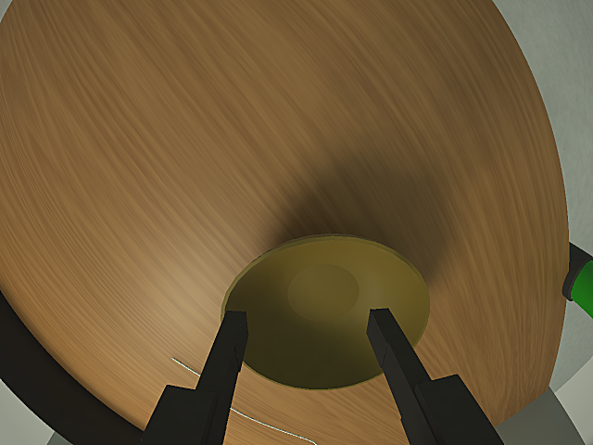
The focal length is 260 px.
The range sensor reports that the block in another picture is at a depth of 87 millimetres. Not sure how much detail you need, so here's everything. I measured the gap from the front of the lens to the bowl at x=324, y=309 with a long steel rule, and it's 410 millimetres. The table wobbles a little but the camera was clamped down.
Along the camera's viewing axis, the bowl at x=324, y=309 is 410 millimetres out.
